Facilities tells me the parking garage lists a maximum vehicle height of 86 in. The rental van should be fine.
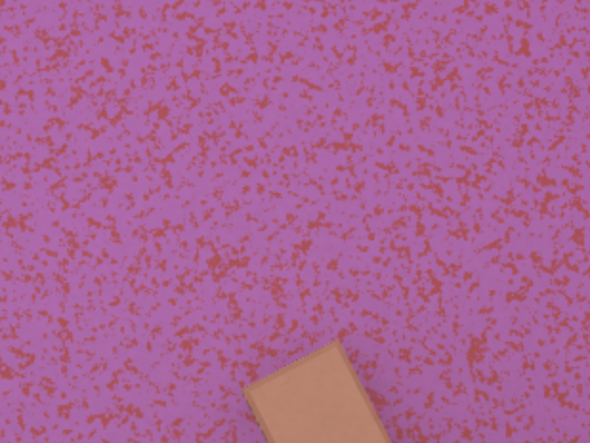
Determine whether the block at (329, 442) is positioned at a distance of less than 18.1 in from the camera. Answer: No.
